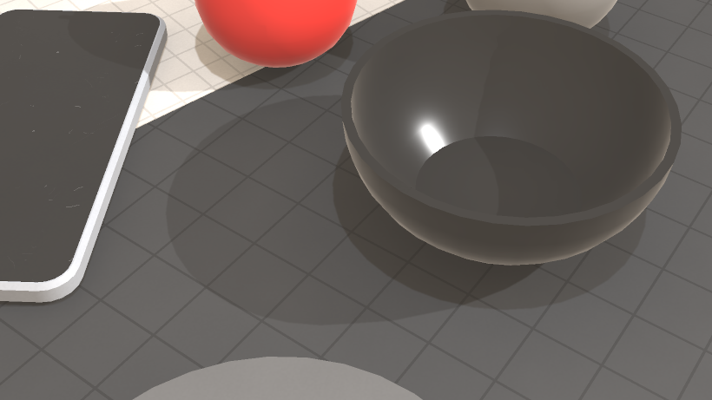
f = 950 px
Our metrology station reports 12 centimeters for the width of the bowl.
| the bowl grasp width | 12 centimeters |
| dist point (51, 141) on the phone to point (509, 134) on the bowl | 19 centimeters |
